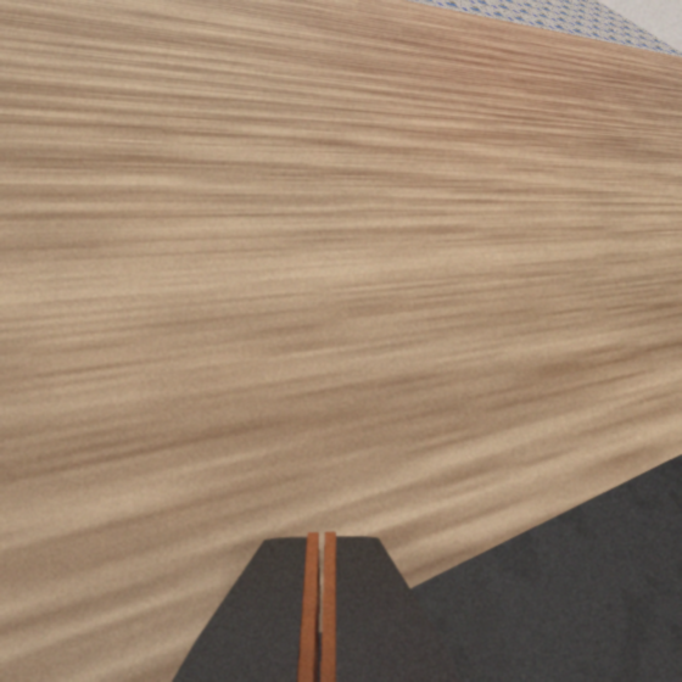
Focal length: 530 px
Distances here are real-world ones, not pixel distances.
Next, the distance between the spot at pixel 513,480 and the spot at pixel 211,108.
0.169 metres.
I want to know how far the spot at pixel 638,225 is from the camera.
0.238 metres.
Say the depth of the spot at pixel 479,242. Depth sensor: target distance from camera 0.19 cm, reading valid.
Roughly 0.19 metres. The 0.19 cm figure must have the wrong number or unit.
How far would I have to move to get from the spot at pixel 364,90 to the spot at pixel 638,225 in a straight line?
0.142 metres.
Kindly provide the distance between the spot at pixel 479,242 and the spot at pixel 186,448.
0.13 metres.
